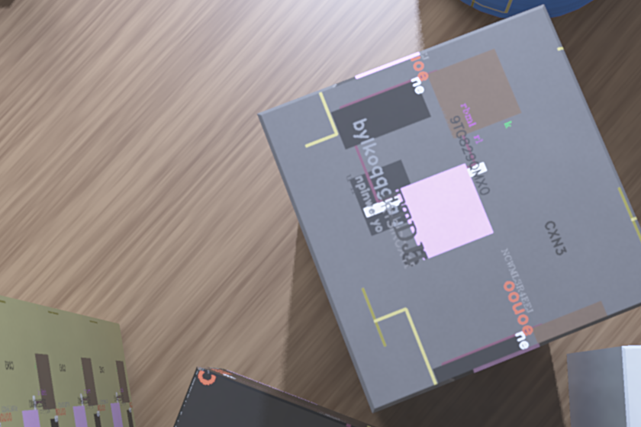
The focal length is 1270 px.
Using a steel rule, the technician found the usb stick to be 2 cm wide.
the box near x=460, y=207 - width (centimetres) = 7
